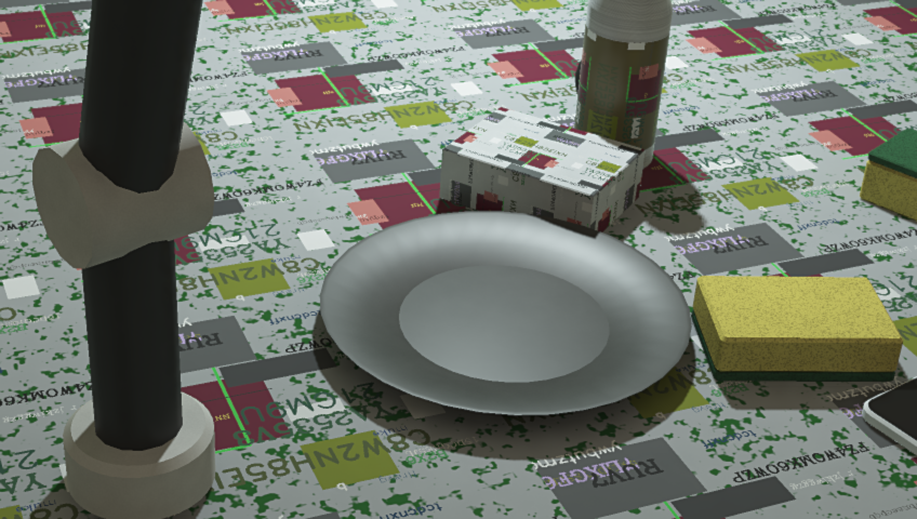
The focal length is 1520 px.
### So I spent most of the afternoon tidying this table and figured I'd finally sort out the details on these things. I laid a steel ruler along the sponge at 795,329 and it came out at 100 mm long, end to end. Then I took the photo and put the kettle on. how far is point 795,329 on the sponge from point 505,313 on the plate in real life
about 148 mm

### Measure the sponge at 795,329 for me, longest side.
100 mm

